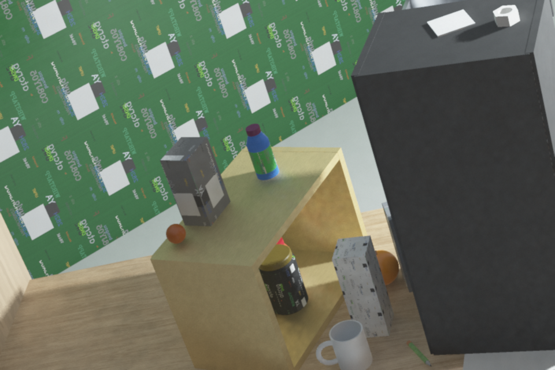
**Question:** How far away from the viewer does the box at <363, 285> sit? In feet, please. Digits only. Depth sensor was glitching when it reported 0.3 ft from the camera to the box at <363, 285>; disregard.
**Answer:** 8.2

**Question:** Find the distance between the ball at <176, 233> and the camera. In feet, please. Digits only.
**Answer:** 8.2

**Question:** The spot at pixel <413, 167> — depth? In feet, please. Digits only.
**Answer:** 7.3

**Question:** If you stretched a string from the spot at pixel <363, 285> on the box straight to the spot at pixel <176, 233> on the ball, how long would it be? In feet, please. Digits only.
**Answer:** 1.3

